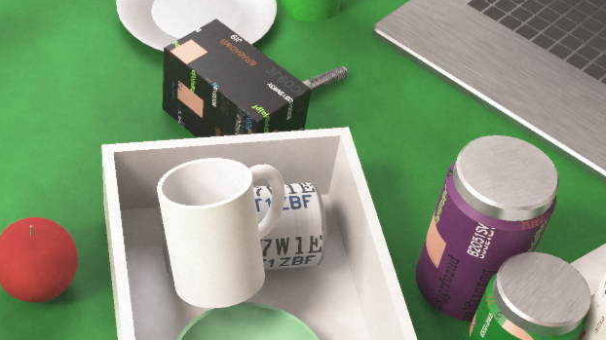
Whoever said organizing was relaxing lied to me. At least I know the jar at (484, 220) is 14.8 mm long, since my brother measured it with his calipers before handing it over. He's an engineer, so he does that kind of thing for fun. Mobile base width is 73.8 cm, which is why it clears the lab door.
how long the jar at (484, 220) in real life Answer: About 14.8 cm, going by the photo. Is 14.8 mm a typo?
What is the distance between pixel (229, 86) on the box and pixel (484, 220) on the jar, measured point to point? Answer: About 24.8 cm, straight-line.
